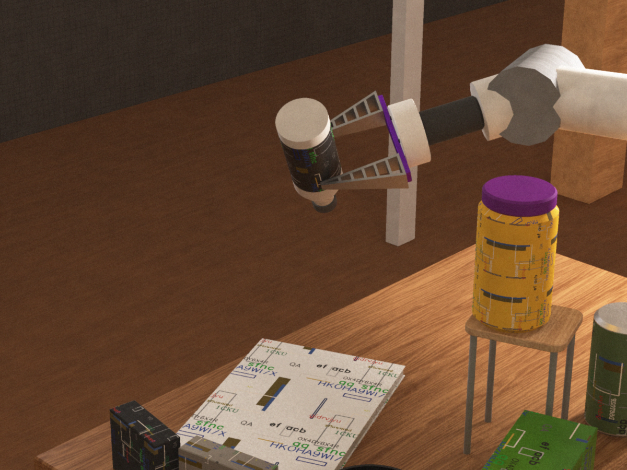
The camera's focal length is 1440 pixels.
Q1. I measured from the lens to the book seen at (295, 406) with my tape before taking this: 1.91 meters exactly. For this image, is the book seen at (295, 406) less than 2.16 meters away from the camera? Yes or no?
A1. Yes

